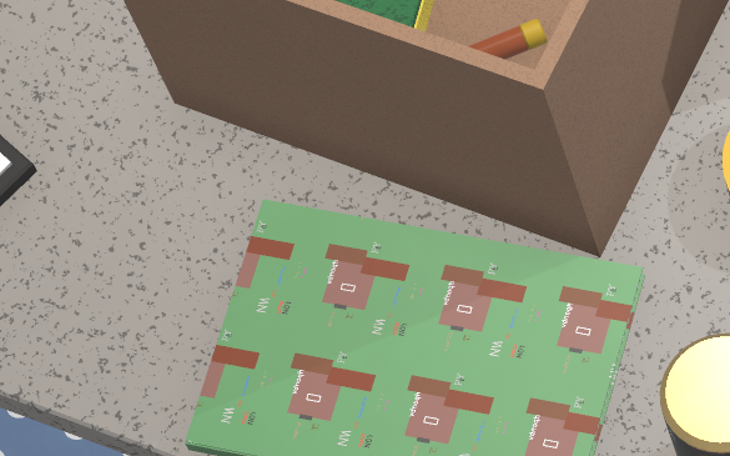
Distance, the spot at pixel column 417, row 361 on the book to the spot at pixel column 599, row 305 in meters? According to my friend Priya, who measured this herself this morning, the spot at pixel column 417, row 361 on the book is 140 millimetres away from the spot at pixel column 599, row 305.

0.14 metres

